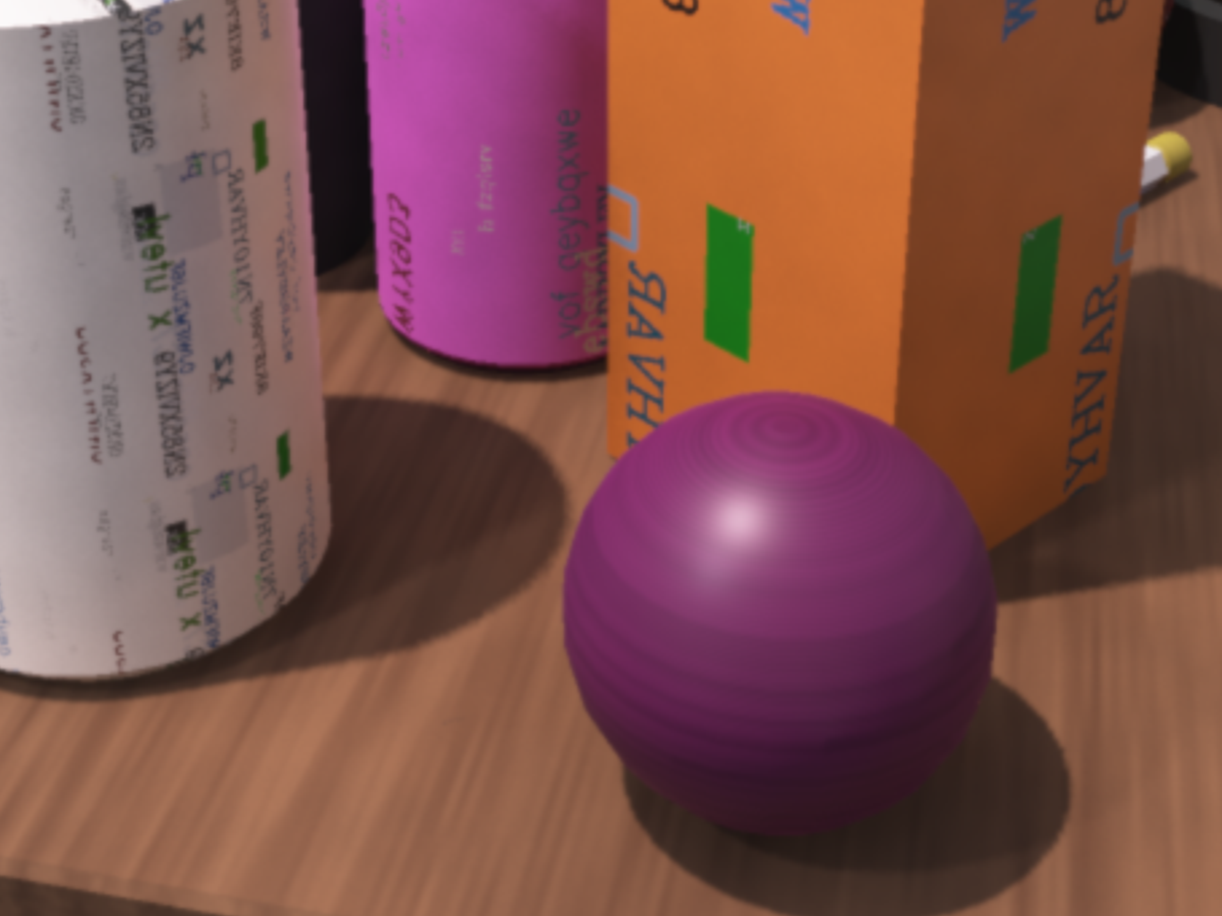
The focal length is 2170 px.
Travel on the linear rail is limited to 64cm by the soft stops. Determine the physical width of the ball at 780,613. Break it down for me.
Distance from the camera ~ 32.1 cm
Edge pixels: (565, 613), (995, 613)
Apparent size = 995 - 565 = 430 px
True size = distance from the camera * apparent size / focal length = 32.1 * 430 / 2170 = 6.4 cm
